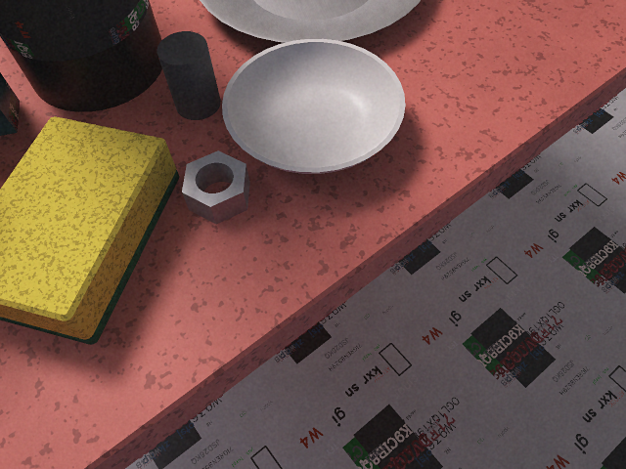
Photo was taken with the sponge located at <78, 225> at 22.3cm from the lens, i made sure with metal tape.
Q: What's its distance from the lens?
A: 22.3cm
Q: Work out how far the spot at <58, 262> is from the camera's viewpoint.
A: 21.4cm
